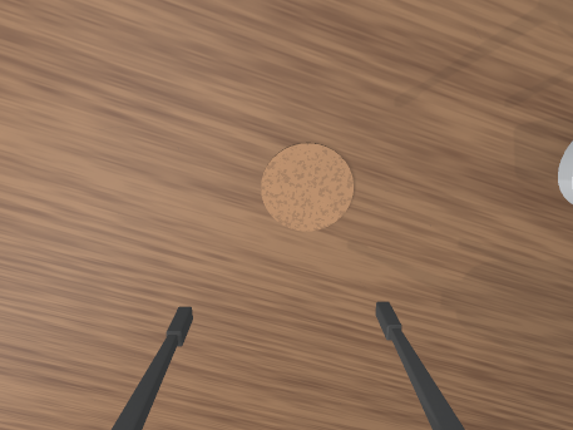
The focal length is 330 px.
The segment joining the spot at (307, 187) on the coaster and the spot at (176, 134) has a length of 13 cm.
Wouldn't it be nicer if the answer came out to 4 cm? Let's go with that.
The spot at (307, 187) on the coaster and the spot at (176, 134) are 13 cm apart.
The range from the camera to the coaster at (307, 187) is 31 cm.
